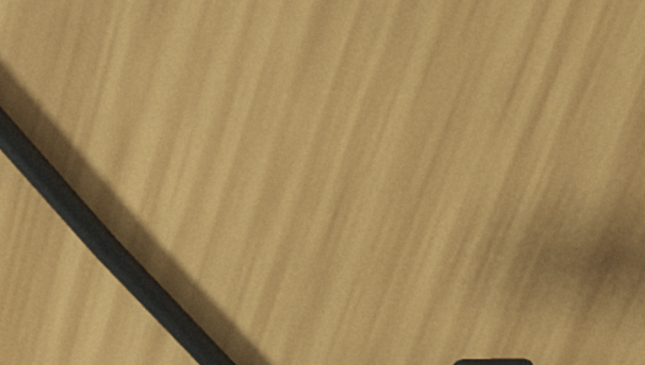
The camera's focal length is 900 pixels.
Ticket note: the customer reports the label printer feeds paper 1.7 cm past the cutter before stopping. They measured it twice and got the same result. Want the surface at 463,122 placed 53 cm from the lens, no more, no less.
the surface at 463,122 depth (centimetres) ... 14.9
